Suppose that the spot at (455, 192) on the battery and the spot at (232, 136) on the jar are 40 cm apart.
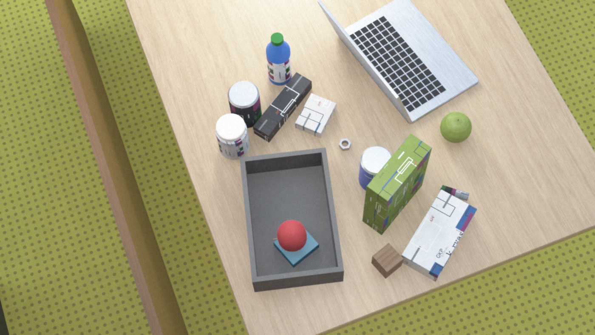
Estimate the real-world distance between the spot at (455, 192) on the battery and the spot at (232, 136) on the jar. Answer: 40 cm
